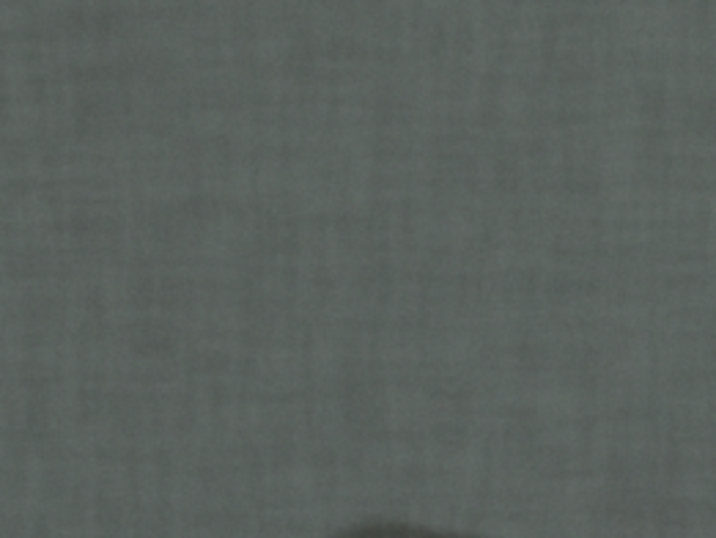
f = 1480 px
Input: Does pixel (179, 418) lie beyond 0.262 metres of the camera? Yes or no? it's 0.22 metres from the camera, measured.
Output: No
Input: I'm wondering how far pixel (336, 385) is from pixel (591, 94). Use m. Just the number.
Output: 0.058
